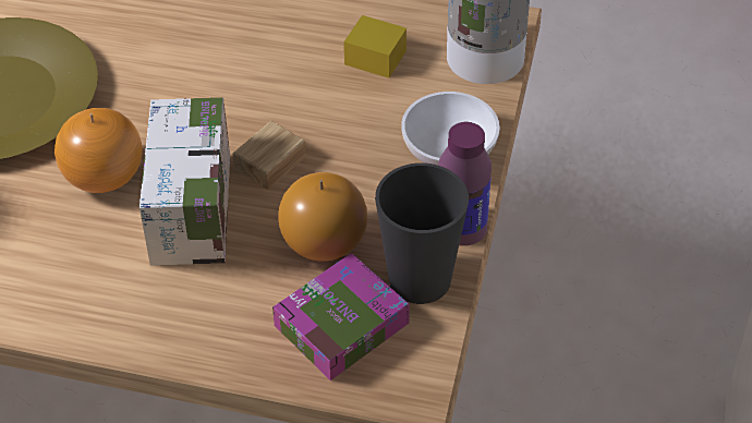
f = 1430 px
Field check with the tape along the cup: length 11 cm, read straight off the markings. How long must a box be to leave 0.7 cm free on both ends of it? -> 12.4 cm
